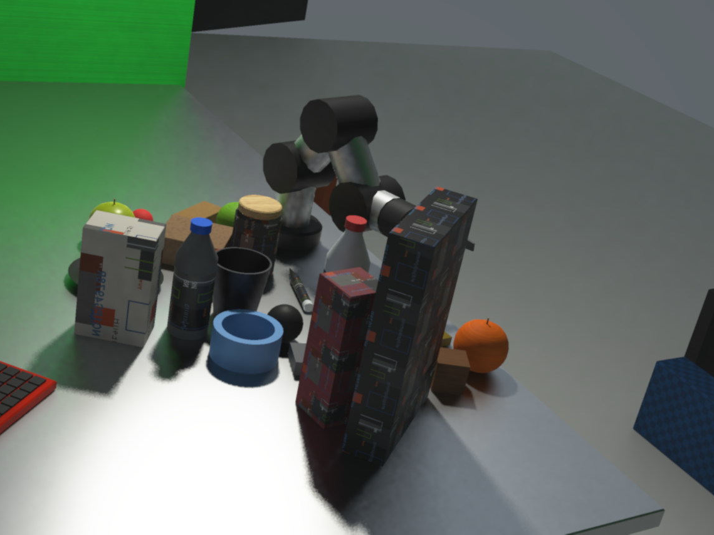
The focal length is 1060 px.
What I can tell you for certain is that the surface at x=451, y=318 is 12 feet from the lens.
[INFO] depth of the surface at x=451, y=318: 12 feet
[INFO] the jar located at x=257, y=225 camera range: 5.8 feet
